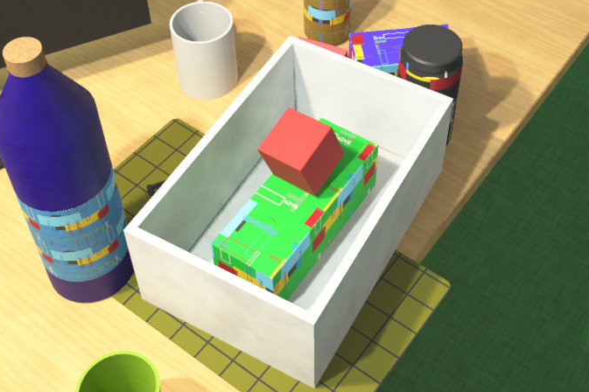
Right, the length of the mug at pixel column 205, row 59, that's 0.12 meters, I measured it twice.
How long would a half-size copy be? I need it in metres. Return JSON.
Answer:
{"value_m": 0.06}
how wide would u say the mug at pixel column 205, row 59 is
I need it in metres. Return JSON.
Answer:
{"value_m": 0.07}
